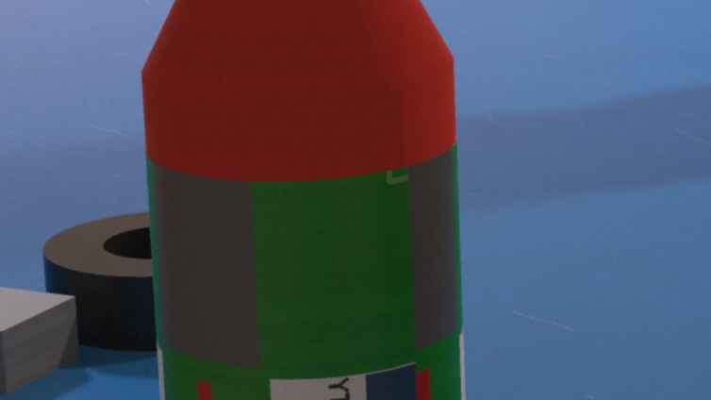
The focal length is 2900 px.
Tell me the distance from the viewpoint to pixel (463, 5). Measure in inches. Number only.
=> 44.1
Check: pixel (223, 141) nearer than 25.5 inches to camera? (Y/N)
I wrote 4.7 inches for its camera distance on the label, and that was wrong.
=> Y
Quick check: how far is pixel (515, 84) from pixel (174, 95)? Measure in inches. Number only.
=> 18.6
